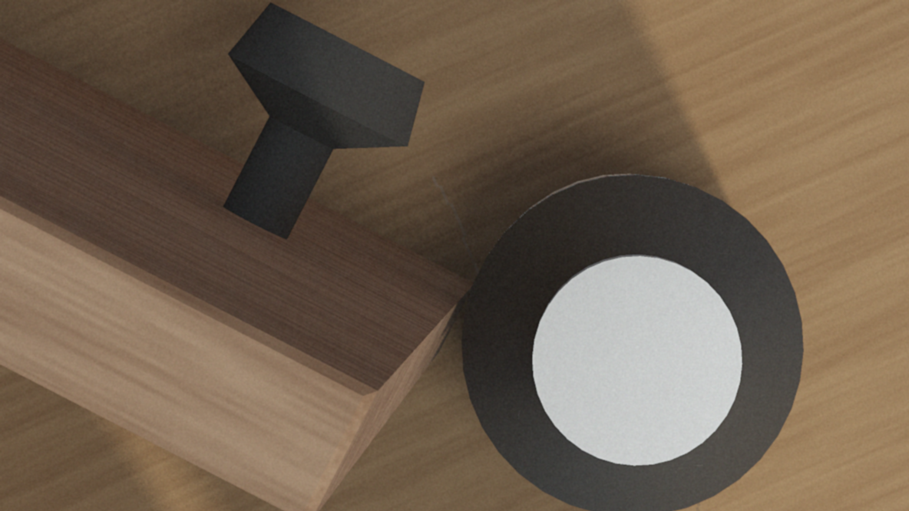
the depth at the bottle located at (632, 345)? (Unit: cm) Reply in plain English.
Measured from the camera, the bottle located at (632, 345) is 60 cm away.

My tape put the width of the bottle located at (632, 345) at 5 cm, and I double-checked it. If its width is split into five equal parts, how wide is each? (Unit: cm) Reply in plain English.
That would be 1 cm.

